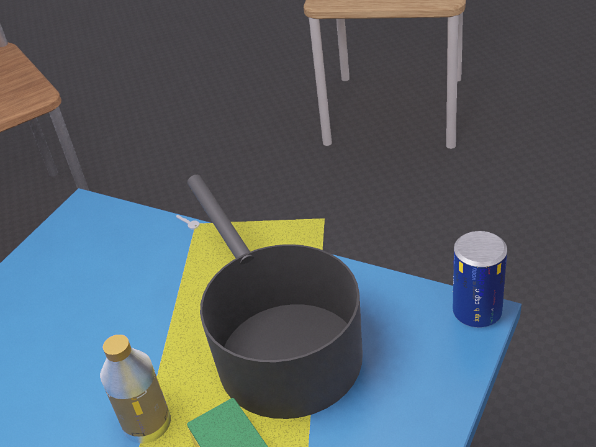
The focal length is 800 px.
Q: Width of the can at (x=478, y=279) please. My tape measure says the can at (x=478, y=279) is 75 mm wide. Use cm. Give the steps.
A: True size = 7.5 cm, as given
No estimate is needed, so the answer is 7.5 cm.
